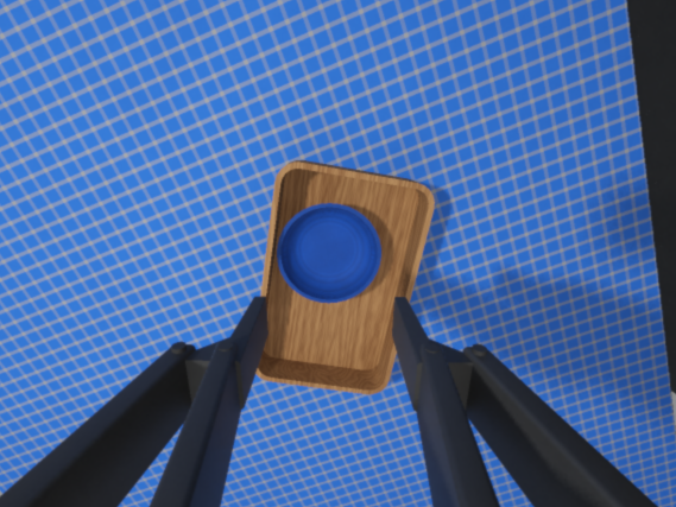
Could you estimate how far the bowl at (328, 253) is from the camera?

30 cm.

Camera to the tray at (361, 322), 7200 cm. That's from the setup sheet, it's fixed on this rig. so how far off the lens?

About 32.3 cm, going by the photo. Is 7200 cm a typo?

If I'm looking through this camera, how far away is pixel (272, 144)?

28 cm.

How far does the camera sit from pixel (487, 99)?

27.7 cm.

